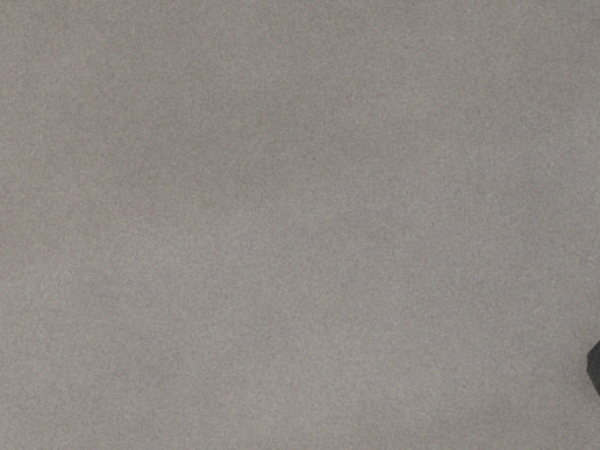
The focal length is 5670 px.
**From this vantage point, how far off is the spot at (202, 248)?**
1146 mm.

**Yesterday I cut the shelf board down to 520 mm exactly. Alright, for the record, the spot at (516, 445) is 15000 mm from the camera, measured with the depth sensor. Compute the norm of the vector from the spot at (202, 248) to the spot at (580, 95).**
86 mm.

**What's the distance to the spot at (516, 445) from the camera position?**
I think there's been a mix-up: it looks like 1118 mm, not 15000 mm.

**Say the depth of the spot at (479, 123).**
1162 mm.

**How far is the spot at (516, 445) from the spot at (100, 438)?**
82 mm.

